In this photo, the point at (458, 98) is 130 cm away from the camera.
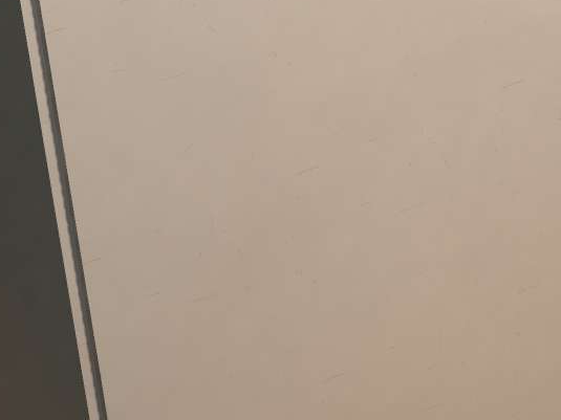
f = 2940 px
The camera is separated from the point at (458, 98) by 130 cm.
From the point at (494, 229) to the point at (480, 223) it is 1 cm.
